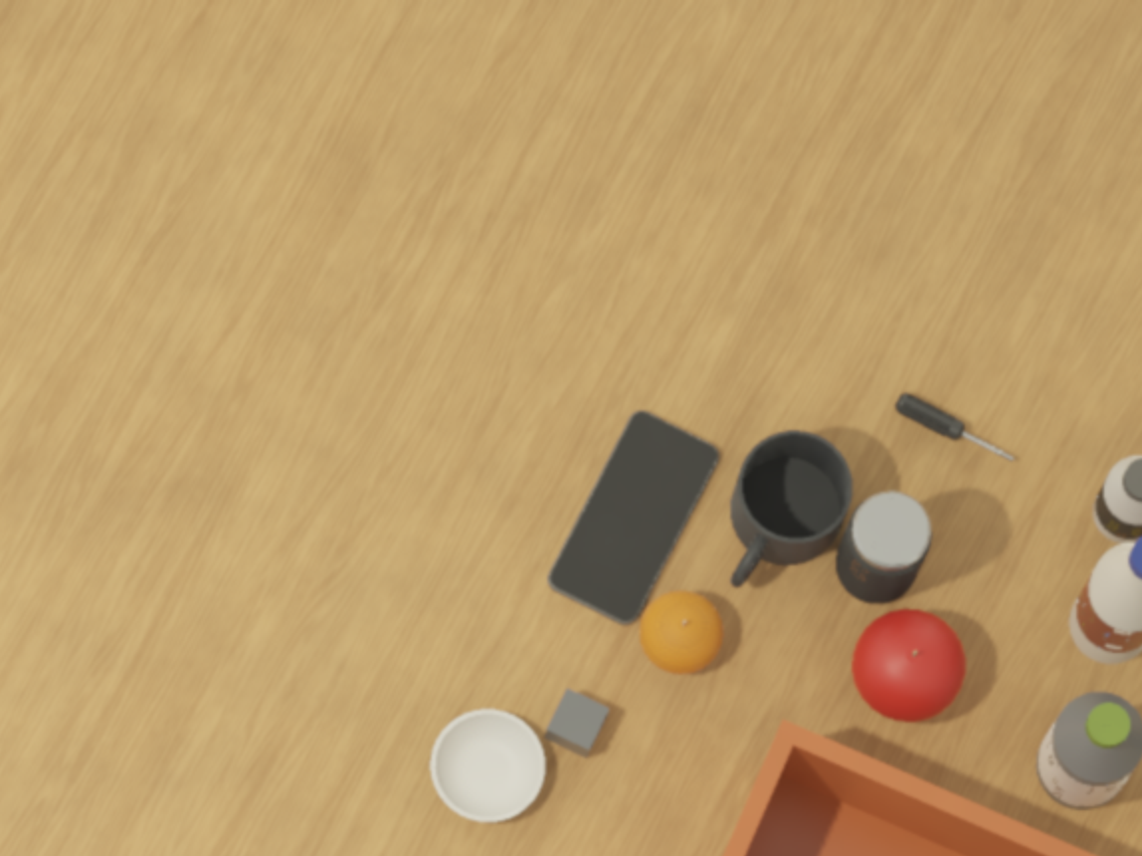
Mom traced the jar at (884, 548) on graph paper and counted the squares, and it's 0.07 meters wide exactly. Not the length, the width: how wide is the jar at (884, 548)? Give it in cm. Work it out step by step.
Actual size ≈ 7.0 cm (from the question)
Answer: 7.0 cm
